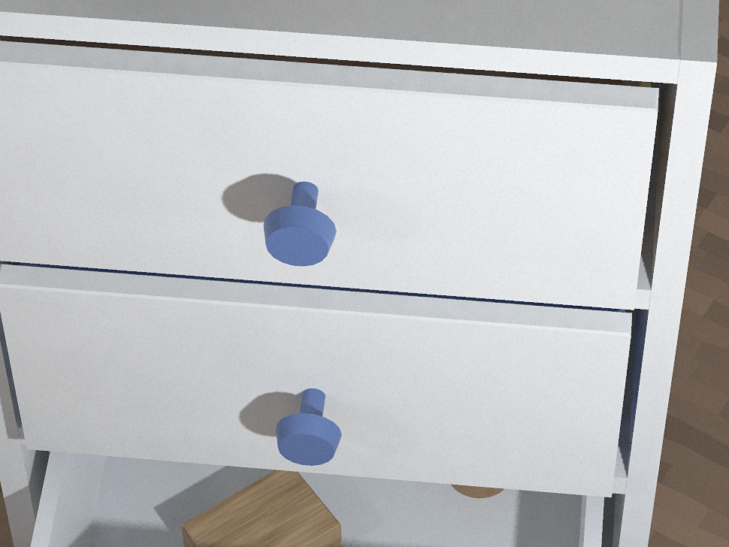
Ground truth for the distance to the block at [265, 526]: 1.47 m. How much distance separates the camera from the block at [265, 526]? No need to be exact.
The depth of the block at [265, 526] is 1.47 m.
